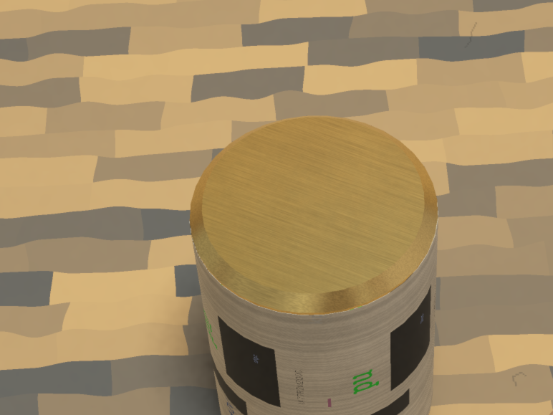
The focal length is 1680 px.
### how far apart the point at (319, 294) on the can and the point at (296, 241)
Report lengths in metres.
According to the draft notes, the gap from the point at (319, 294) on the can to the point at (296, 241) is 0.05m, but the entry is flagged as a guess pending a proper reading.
About 0.02m, straight-line.

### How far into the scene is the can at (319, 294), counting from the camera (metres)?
The depth is 0.48m.

